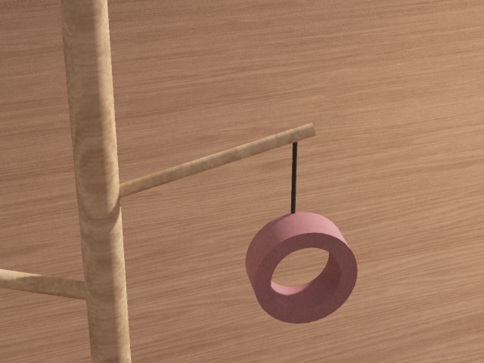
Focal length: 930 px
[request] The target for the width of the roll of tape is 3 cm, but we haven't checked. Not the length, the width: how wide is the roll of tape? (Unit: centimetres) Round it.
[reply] ~5 cm
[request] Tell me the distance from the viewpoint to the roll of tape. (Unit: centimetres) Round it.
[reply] ~43 cm
